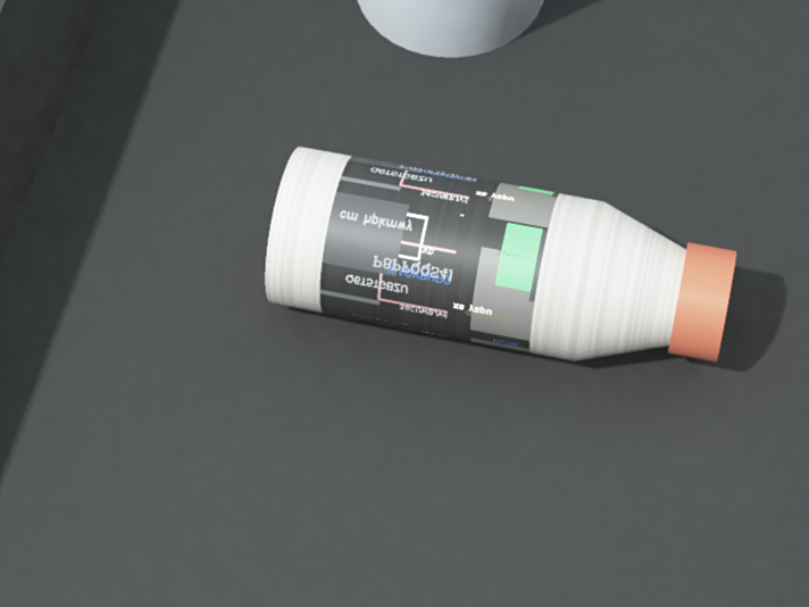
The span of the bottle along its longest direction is 12 cm.
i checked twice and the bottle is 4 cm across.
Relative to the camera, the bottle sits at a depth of 56 cm.
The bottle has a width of 4 cm.
